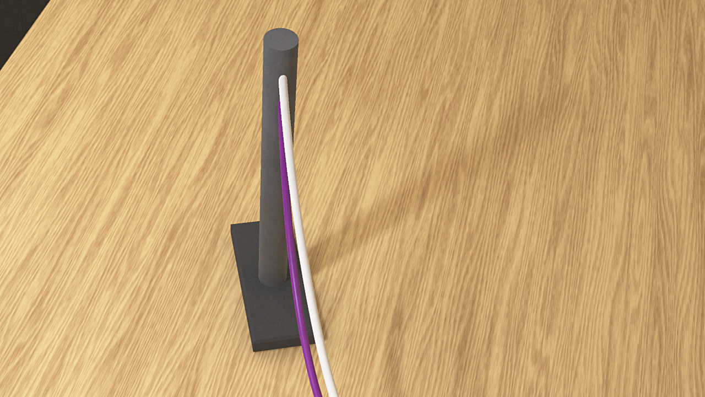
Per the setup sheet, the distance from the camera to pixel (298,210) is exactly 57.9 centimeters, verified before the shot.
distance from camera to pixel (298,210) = 57.9 centimeters
